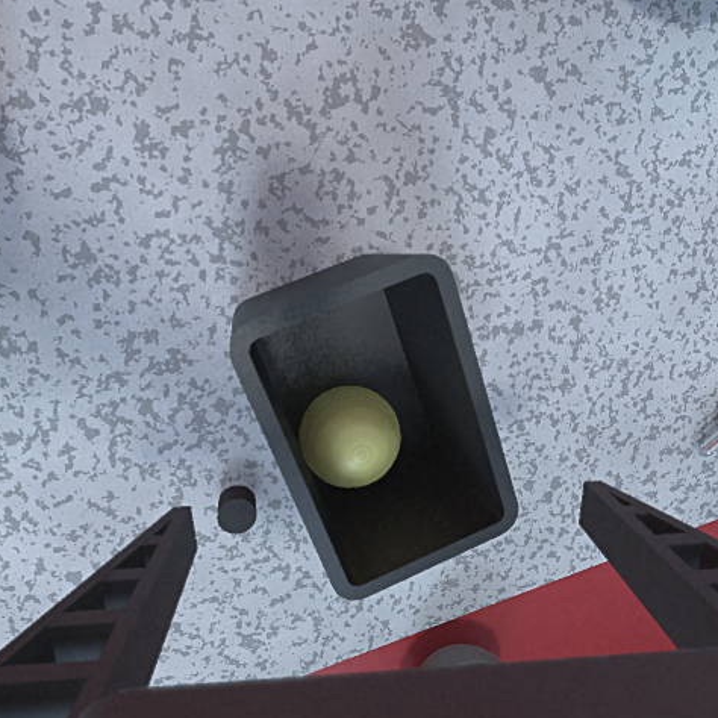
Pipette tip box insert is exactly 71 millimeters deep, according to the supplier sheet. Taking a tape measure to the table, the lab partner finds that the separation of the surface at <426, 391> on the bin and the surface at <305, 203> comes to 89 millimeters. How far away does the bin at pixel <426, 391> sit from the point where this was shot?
199 millimeters
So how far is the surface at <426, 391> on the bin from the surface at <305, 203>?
89 millimeters
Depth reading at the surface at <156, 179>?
176 millimeters
